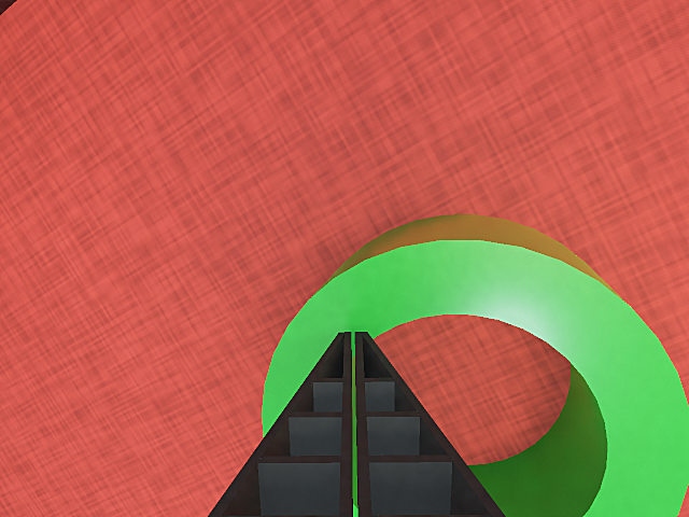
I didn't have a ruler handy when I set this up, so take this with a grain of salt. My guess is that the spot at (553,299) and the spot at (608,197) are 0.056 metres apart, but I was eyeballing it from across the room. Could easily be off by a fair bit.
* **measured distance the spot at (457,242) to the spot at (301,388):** 0.054 metres
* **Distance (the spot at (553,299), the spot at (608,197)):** 0.057 metres
